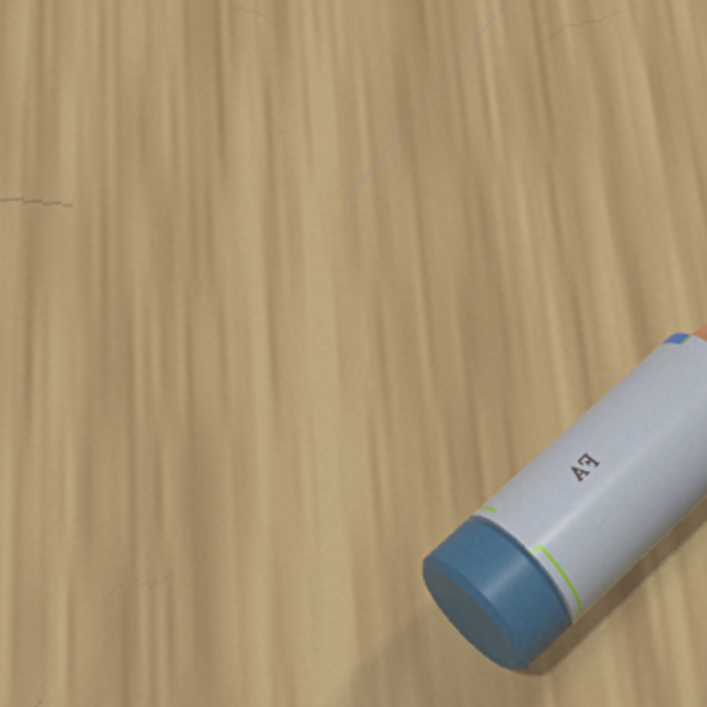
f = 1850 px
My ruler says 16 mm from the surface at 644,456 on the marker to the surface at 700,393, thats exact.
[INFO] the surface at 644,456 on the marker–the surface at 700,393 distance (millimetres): 16
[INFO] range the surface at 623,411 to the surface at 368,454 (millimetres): 51
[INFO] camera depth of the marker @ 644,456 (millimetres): 314
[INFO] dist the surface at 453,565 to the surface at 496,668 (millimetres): 27
